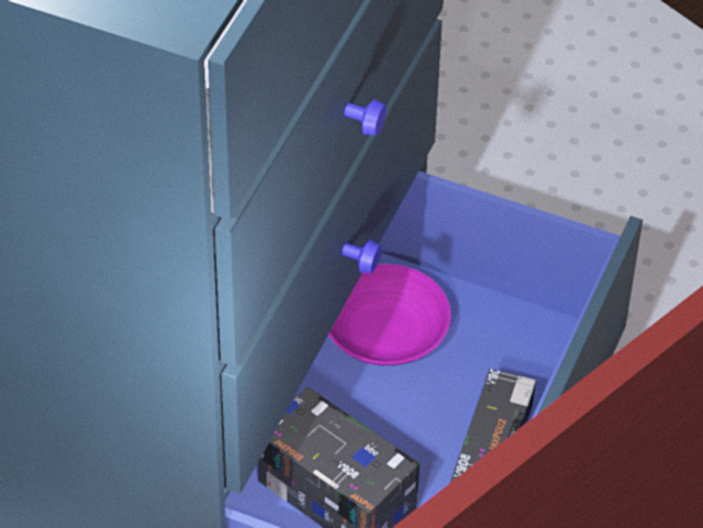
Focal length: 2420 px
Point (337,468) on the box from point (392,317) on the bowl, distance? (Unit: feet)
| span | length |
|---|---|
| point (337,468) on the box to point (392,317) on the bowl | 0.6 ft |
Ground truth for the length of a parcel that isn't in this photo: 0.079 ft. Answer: 0.6
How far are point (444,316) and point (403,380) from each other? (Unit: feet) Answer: 0.2
